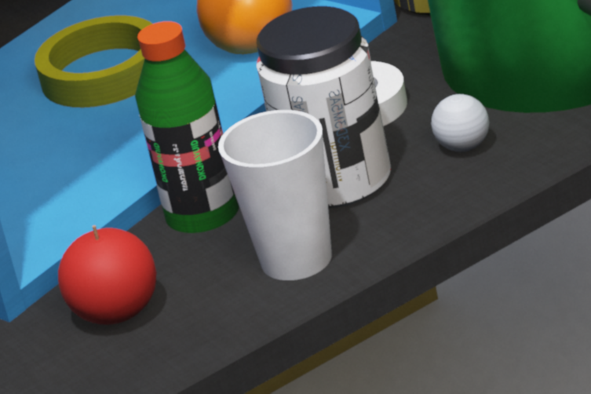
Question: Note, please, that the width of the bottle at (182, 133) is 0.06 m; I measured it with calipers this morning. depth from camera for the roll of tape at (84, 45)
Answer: The camera is 2.12 m from the roll of tape at (84, 45).

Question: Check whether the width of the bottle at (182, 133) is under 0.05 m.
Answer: no

